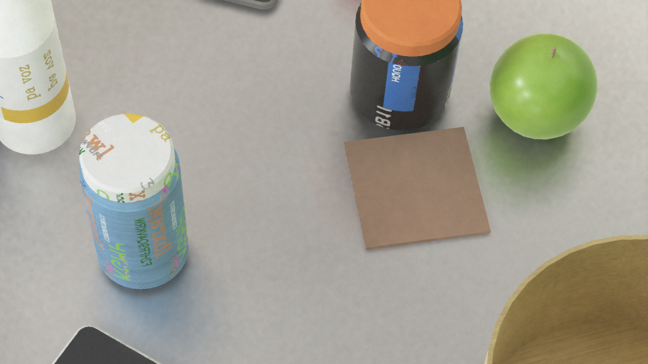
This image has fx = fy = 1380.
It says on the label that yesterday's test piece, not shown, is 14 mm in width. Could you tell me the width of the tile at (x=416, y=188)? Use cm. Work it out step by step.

Distance ≈ 98.9 cm
Opposite edges: (355, 195), (477, 179)
Apparent size = √((477 - 355)² + (195 - 179)²) = 123 px
Physical size = distance · apparent size / focal length = 98.9 · 123 / 1380 = 8.8 cm
